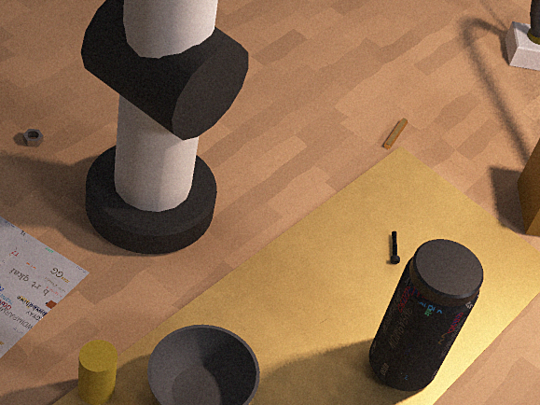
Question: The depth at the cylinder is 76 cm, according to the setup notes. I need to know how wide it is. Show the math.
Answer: Depth ≈ 76.0 cm (your figure)
Edge pixels: (78, 371), (114, 372)
Apparent size = √((114 − 78)² + (372 − 371)²) = 36 px
Focal length ≈ 980 px
Physical size = depth × apparent size / focal length = 76.0 × 36 / 980 = 2.8 cm
